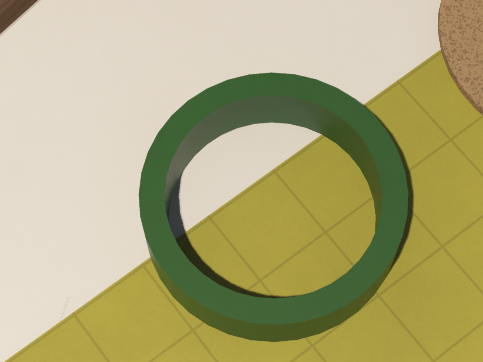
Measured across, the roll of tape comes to 3.7 inches.
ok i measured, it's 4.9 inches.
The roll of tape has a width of 4.9 inches.
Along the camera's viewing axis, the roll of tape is 23.6 inches out.
